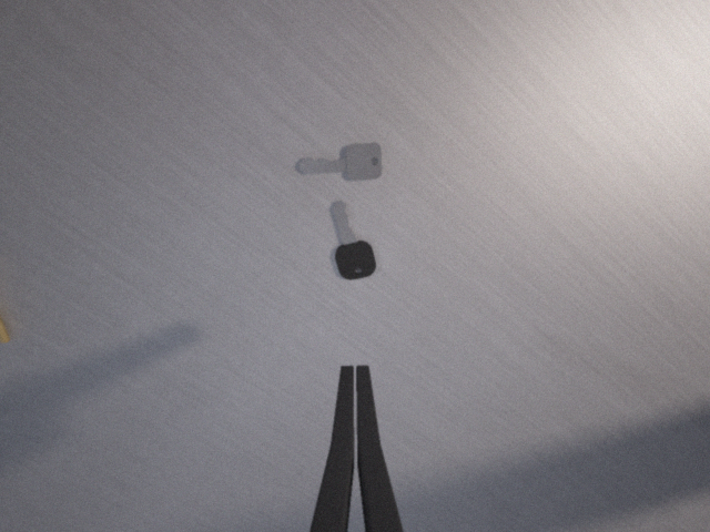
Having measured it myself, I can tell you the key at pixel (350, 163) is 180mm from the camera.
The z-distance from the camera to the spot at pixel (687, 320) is 208mm.
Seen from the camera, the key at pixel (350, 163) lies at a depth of 180mm.
